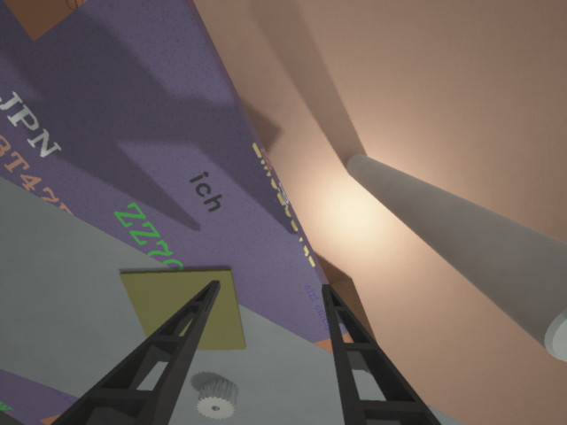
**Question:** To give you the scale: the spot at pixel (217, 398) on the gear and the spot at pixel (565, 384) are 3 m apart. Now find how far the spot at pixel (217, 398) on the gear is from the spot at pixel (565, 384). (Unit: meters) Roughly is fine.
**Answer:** 3 m

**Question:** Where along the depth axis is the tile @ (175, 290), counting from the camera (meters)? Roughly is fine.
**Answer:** about 0.26 m

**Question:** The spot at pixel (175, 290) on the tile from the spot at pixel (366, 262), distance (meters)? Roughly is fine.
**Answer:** about 1.29 m

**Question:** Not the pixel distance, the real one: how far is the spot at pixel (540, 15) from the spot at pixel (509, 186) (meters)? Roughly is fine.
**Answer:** about 0.73 m

